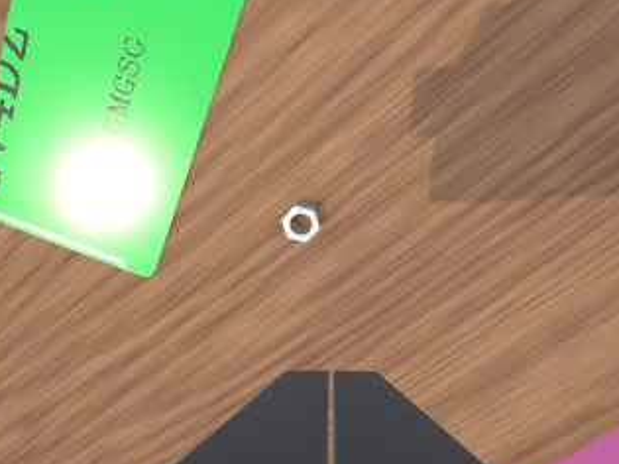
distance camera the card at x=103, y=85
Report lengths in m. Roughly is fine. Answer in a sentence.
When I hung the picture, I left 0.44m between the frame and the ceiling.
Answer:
It's roughly 0.16m from the lens.
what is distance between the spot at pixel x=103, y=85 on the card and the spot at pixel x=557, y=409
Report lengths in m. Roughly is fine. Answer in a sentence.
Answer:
I'd say 0.17m.
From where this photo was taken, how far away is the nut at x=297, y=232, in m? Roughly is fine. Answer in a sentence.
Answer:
I'd say 0.17m.
